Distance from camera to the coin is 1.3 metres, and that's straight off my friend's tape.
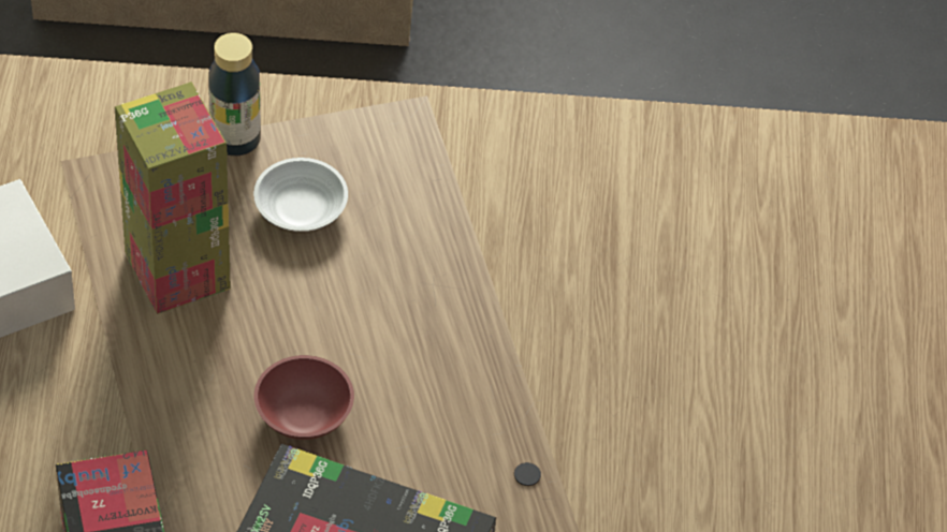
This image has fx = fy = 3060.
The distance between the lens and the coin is 1.3 metres.
